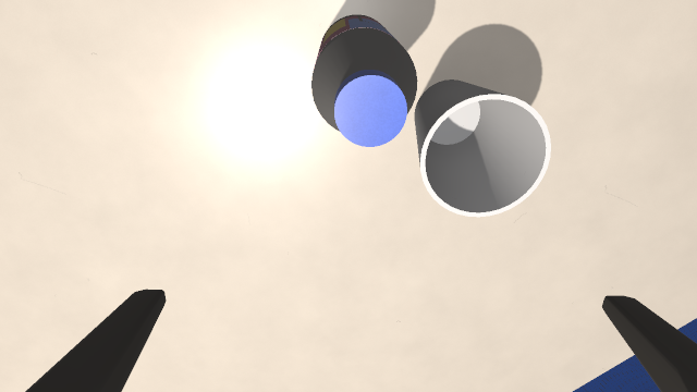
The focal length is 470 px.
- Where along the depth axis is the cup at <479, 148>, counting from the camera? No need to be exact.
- ~34 cm
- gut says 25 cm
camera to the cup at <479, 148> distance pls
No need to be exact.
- ~34 cm
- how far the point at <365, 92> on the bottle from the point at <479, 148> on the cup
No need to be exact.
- ~18 cm
